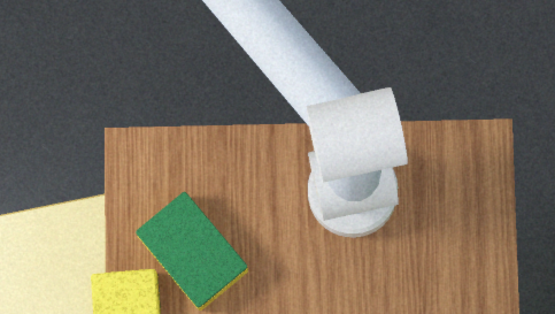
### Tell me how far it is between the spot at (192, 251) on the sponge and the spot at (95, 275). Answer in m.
0.1 m

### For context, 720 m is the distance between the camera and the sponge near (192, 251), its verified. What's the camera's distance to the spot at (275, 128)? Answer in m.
2.35 m

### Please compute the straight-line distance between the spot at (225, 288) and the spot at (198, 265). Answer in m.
0.04 m

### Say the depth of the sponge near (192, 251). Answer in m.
720 m can't be right. It looks like about 2.3 m.

